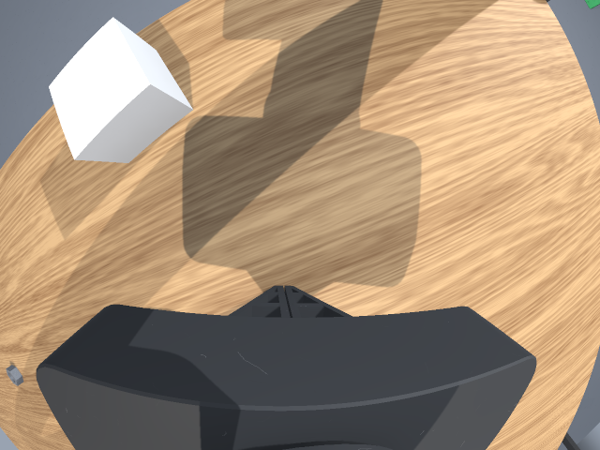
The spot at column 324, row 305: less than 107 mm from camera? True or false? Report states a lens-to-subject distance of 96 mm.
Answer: True.
